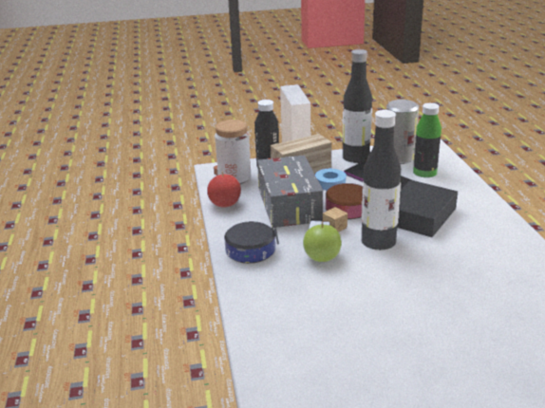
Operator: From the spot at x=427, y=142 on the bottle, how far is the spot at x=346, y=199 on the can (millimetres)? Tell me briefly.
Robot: Just about 231 mm.
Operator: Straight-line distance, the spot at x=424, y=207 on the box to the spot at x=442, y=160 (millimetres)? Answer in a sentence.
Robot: My estimate is 283 mm.
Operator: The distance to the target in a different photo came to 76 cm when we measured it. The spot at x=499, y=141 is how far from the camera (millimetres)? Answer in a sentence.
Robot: The camera is 3049 mm from the spot at x=499, y=141.
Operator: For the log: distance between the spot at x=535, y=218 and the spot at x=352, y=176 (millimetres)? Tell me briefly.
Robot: approx 1387 mm
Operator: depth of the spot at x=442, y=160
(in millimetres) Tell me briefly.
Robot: Close to 1380 mm.
